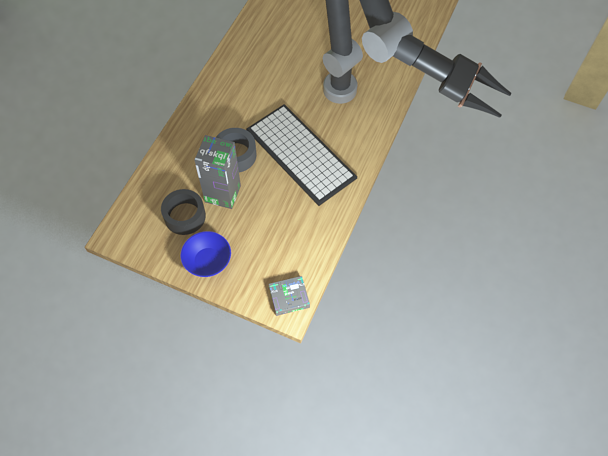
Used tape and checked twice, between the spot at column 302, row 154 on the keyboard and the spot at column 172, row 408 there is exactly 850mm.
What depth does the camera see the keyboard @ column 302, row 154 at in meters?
1.55 m

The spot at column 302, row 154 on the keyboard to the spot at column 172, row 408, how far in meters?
0.85 m

